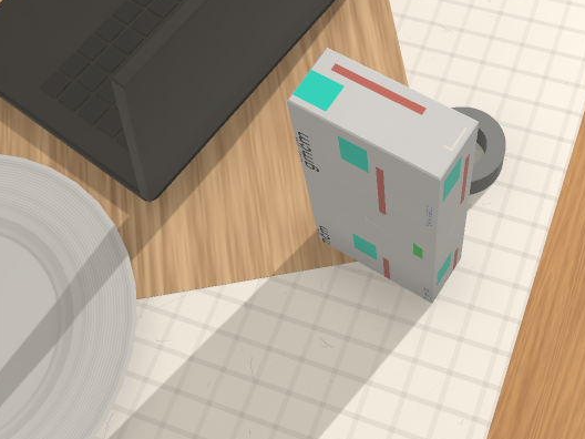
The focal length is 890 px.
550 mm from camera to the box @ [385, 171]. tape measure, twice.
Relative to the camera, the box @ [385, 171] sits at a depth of 550 mm.
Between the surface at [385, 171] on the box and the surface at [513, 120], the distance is 266 mm.
